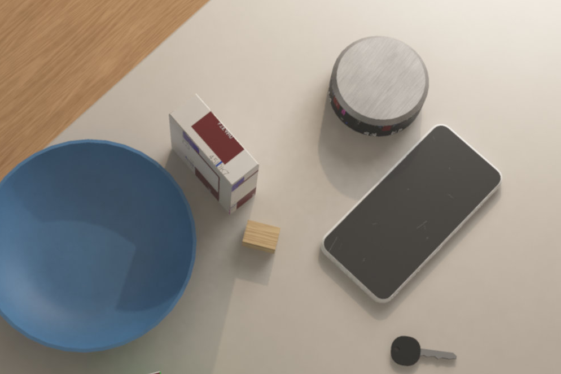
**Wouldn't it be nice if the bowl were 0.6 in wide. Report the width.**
7.2 in

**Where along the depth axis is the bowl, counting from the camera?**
39.2 in

